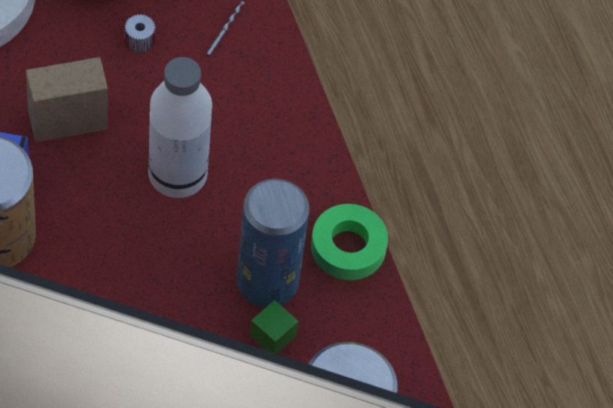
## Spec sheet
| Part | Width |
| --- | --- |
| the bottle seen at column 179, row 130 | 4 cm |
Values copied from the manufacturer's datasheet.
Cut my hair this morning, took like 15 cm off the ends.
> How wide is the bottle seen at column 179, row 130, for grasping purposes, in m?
0.04m
